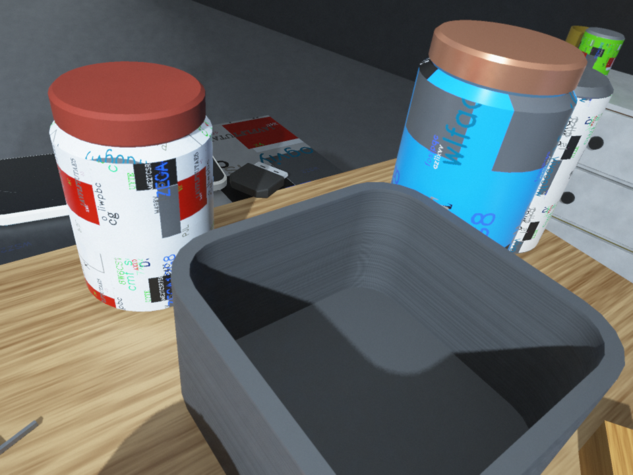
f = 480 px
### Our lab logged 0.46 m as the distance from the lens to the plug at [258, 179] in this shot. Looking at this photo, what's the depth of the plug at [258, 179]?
0.46 m

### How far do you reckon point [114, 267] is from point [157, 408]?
0.089 m

